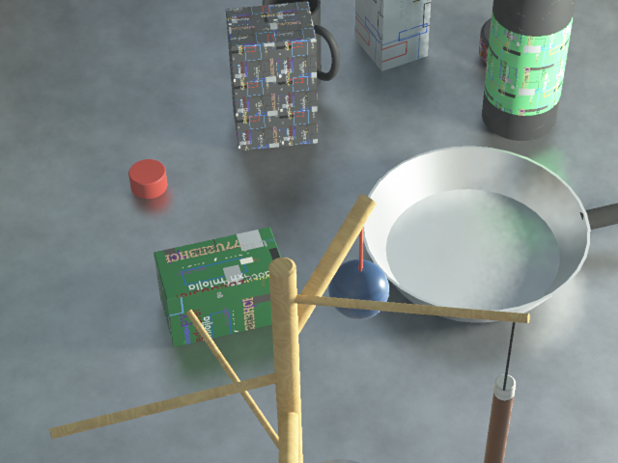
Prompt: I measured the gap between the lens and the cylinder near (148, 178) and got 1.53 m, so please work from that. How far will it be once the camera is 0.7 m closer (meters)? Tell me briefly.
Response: Going by the figure you gave, it's 0.83 m.

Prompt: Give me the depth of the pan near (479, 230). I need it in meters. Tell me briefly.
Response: In camera coordinates, the pan near (479, 230) has a depth of 1.5 m.

